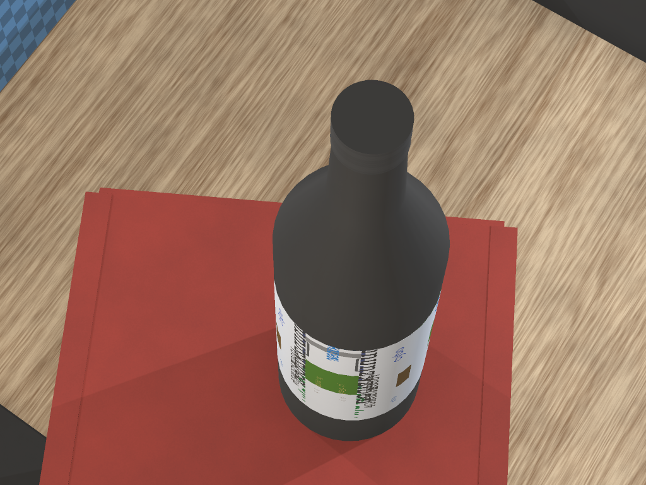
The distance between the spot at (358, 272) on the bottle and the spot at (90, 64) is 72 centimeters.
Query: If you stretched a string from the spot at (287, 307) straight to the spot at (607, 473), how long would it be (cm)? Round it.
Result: ~58 centimeters
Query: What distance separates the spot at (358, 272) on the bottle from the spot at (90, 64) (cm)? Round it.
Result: 72 centimeters
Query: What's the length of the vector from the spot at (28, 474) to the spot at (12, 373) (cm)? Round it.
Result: ~8 centimeters
